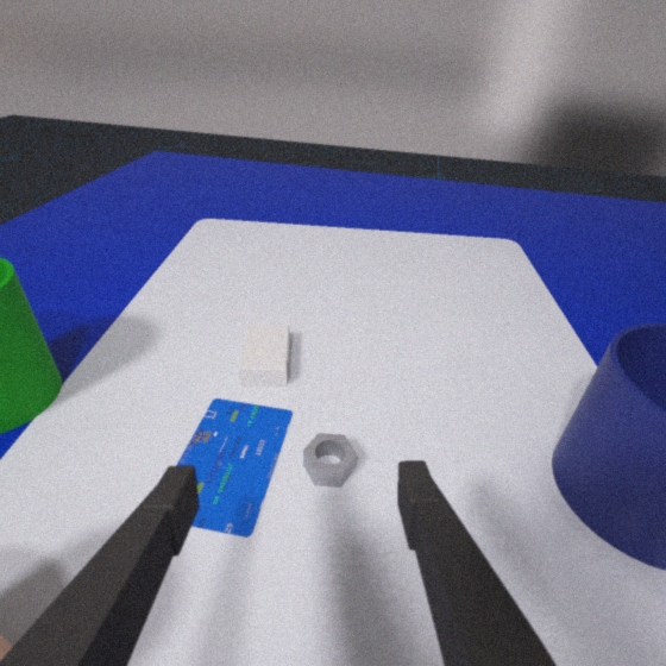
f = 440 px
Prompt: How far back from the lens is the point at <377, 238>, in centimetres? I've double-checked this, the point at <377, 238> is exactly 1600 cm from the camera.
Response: Roughly 50.4 cm. The 1600 cm figure must have the wrong number or unit.

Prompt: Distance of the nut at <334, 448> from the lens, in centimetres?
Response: 25.2 cm

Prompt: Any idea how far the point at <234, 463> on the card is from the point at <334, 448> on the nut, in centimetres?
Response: 5.7 cm

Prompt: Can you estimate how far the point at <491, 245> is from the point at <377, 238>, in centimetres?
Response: 13.1 cm

